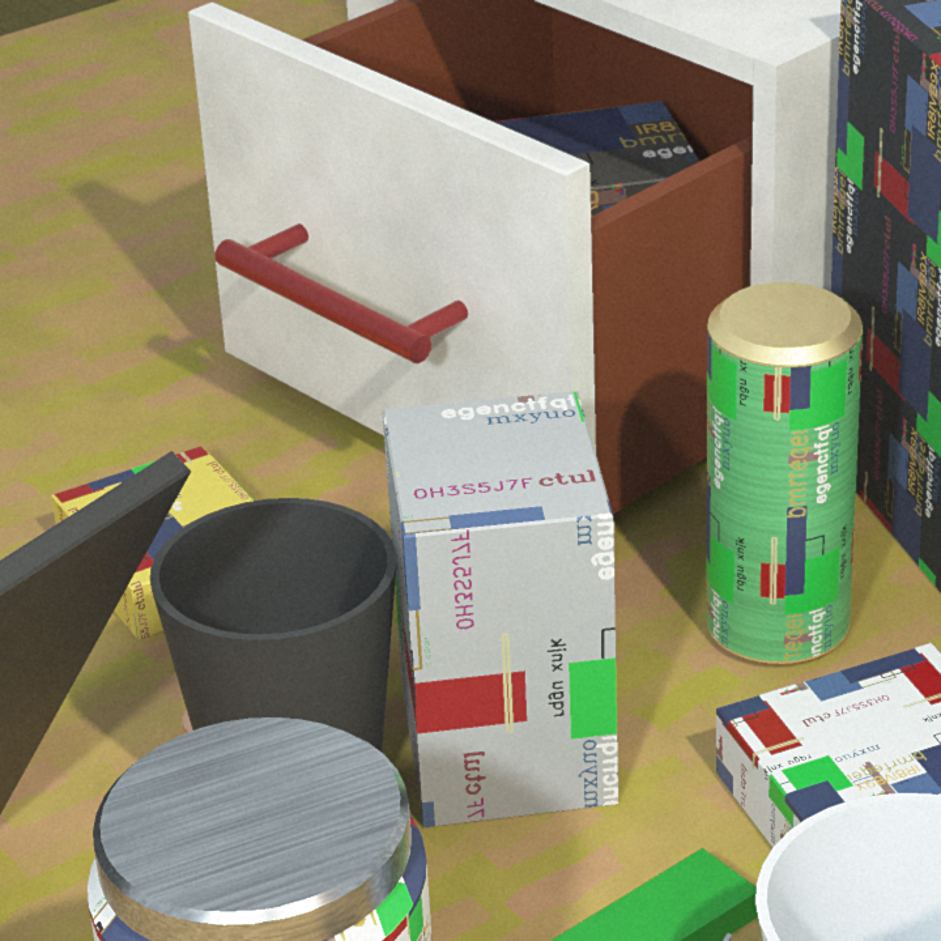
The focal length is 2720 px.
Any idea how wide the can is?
5.2 cm
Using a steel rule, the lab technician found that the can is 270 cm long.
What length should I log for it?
270 cm can't be right. It looks like about 13.9 cm.
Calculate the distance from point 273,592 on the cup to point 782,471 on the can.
17.7 cm
